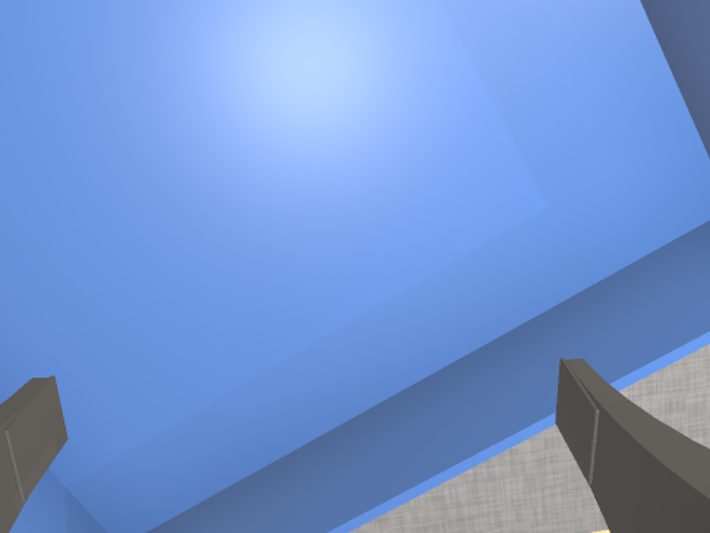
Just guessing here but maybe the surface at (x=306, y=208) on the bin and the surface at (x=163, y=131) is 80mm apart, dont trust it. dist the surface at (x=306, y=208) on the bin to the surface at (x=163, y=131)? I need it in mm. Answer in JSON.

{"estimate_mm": 62}

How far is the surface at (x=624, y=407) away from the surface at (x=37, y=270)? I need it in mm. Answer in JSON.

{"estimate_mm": 238}

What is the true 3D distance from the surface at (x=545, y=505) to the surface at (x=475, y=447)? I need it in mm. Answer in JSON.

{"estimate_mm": 113}

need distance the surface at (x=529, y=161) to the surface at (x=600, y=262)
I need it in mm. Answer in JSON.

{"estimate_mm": 54}

